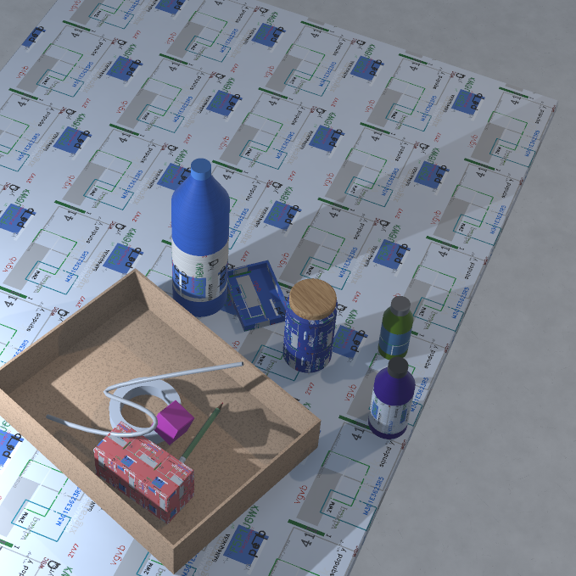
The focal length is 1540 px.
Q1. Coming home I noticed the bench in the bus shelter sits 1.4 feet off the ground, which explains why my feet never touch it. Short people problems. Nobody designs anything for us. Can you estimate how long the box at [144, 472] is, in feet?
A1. 0.5 feet.

